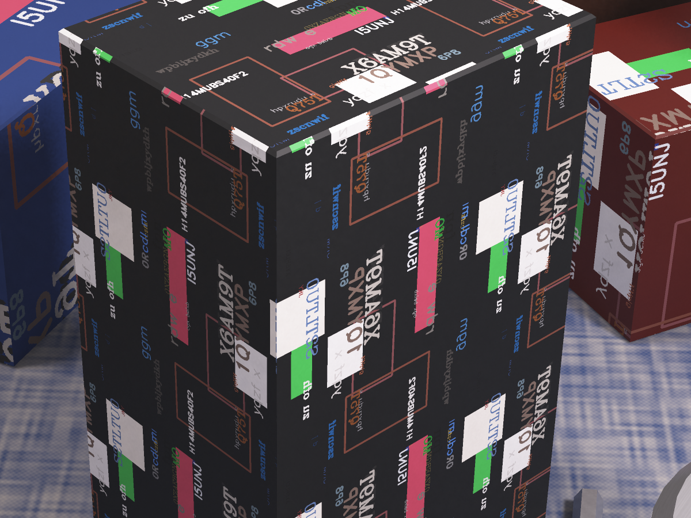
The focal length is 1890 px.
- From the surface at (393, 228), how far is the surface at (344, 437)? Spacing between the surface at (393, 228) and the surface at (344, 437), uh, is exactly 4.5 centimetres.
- 4.5 centimetres.
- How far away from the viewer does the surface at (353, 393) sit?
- Approx. 36.4 centimetres.
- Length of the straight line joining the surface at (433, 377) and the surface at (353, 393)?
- Approx. 2.3 centimetres.
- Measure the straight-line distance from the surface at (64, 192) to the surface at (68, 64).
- Approx. 15.3 centimetres.
